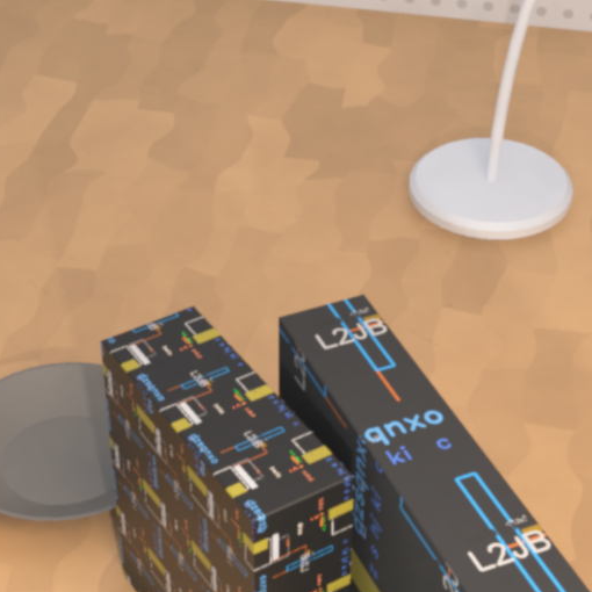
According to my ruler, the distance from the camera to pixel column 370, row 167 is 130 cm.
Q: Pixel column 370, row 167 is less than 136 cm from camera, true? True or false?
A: True
